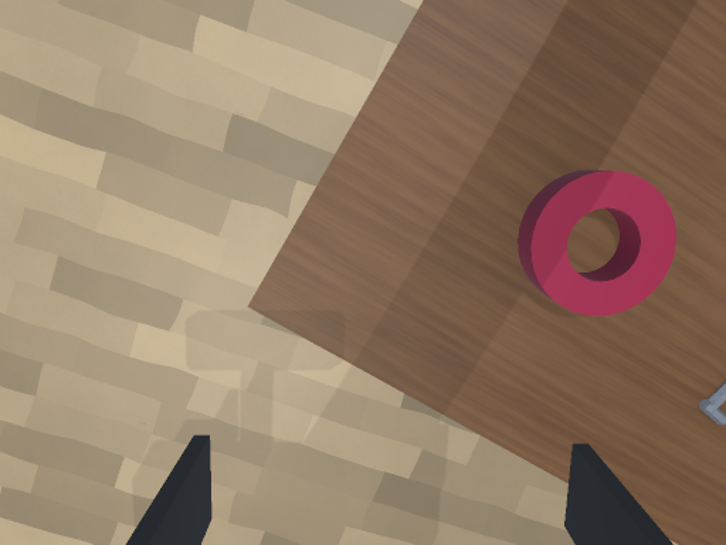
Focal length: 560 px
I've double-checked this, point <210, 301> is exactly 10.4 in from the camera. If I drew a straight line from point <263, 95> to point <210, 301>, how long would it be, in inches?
3.8 in
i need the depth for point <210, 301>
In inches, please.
10.4 in
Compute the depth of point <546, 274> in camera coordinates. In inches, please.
9.6 in
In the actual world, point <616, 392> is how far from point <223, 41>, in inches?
9.8 in
